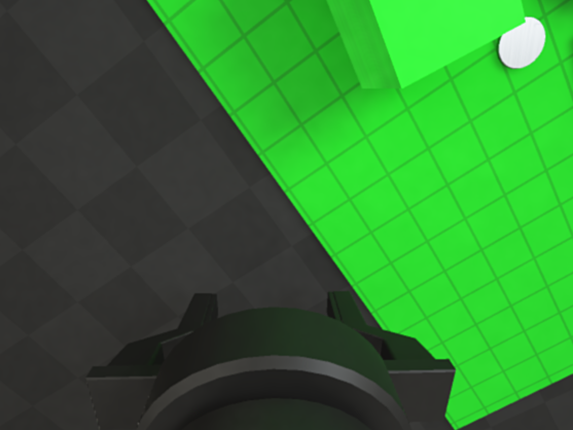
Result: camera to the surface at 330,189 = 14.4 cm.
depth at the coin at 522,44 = 12.8 cm
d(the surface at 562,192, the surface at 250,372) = 15.3 cm
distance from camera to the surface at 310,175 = 14.2 cm
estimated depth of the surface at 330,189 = 14.4 cm
